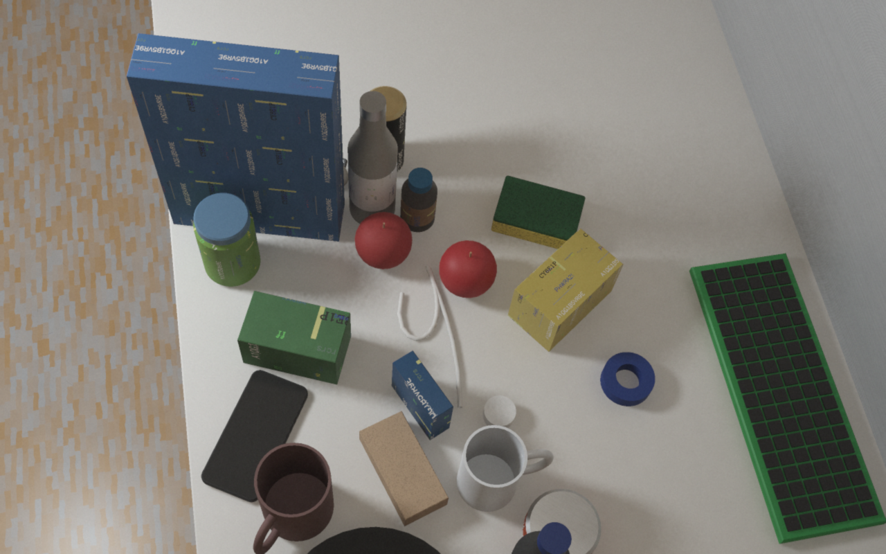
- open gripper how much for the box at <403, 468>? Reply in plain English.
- About 0.06 m.
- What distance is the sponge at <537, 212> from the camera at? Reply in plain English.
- Maybe 1.4 m.
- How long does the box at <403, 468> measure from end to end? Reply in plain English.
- My estimate is 0.12 m.
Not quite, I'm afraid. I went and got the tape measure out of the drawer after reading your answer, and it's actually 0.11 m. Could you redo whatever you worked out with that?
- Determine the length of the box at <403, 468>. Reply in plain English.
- 0.11 m end to end.
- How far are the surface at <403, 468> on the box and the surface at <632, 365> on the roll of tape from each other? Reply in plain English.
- 0.28 m
